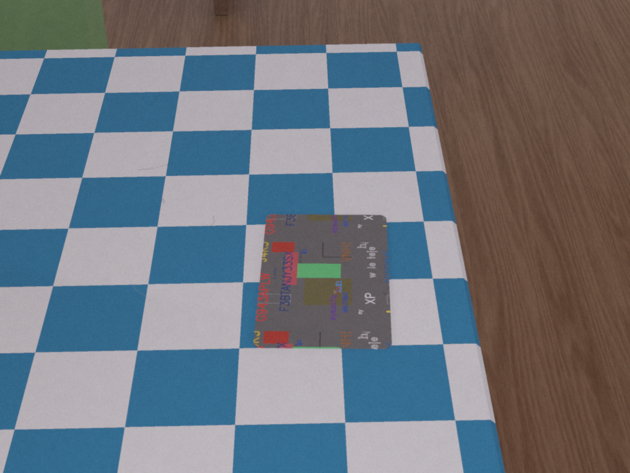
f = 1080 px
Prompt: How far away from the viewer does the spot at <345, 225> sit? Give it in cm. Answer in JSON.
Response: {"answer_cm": 48.2}

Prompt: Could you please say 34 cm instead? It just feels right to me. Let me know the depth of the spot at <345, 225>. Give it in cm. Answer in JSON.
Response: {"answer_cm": 48.2}

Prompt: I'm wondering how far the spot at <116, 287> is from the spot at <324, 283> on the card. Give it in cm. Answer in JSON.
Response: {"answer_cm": 8.6}

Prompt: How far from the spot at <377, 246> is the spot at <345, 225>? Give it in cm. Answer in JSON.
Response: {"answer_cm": 2.1}

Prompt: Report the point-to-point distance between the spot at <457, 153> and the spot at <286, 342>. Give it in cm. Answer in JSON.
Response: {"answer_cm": 183}

